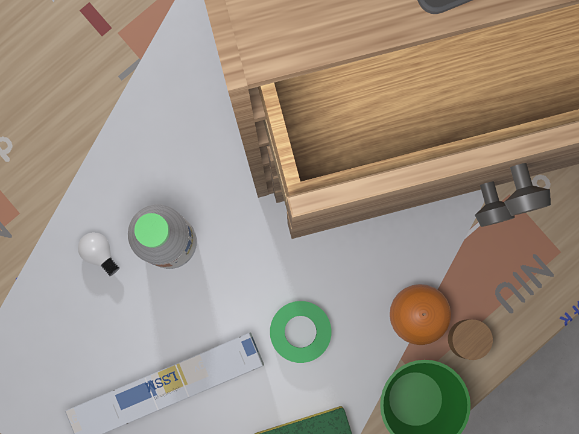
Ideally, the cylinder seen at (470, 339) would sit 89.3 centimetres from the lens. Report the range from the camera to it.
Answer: 111.3 centimetres
